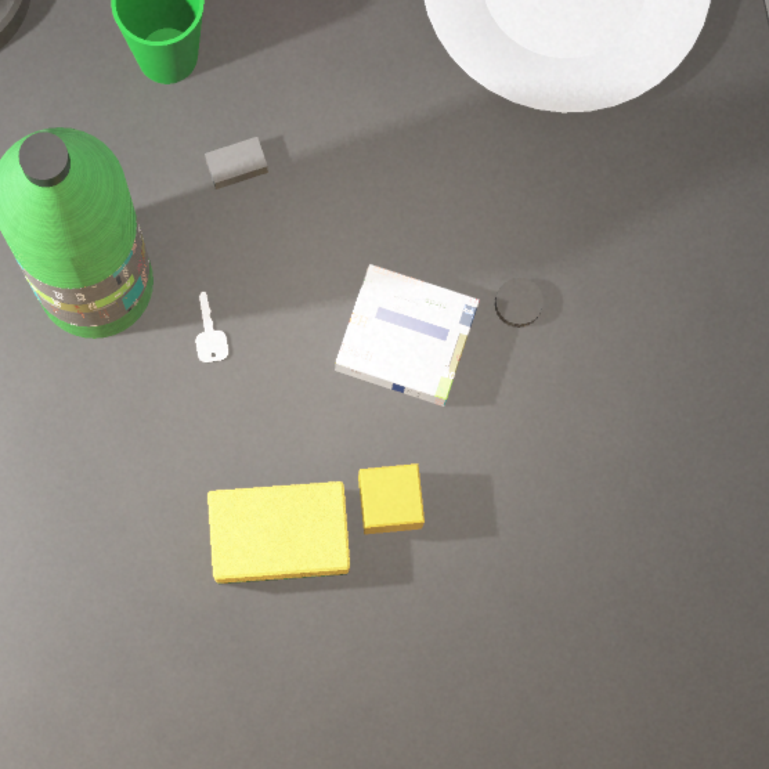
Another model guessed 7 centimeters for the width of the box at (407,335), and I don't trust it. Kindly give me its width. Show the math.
Distance ≈ 151.7 cm
Edges: (351, 316), (461, 353)
Apparent size = √((461 − 351)² + (353 − 316)²) = 116 px
Focal length ≈ 2060 px
True size = distance × apparent size ÷ focal length = 151.7 × 116 ÷ 2060 = 8.5 cm
